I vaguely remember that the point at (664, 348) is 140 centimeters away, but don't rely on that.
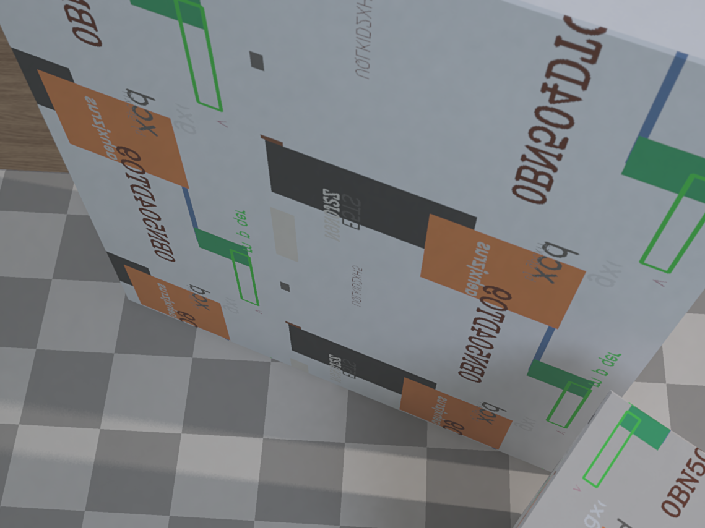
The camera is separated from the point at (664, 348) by 46.4 centimeters.
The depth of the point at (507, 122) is 23.6 centimeters.
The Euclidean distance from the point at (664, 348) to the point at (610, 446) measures 20.4 centimeters.
